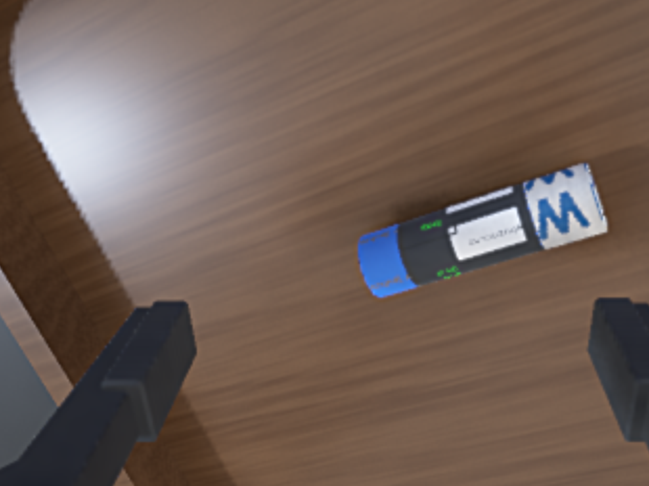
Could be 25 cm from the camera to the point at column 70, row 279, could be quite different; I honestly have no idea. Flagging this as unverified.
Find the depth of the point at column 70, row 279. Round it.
Roughly 18 cm
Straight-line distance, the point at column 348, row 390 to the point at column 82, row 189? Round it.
Roughly 8 cm
